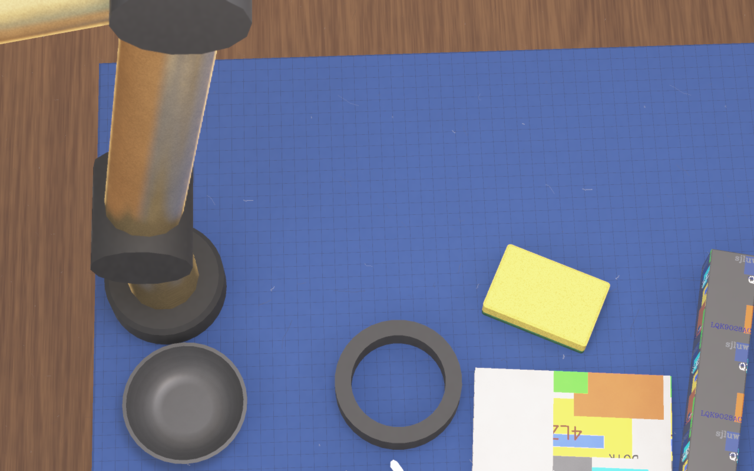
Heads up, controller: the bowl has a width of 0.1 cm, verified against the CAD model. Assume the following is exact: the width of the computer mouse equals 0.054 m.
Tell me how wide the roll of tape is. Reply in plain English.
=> I'd estimate 0.1 m.
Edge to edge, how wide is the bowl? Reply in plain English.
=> That 0.1 cm doesn't fit this picture. I'd estimate 0.1 m.
